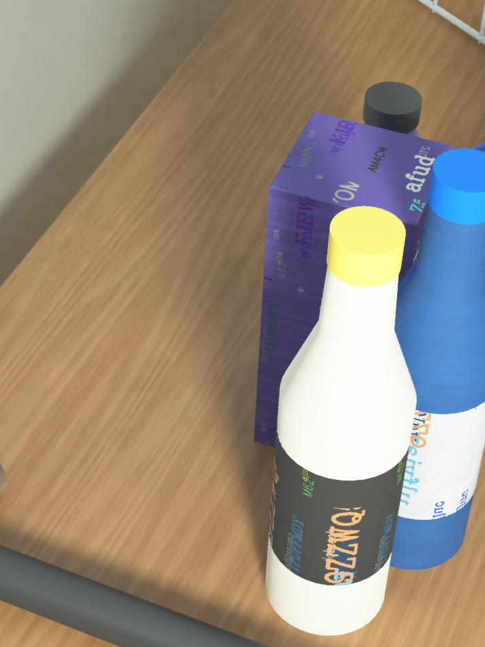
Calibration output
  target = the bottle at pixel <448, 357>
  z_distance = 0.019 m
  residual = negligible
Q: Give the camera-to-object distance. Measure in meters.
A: 0.019 m can't be right. It looks like about 0.66 m.
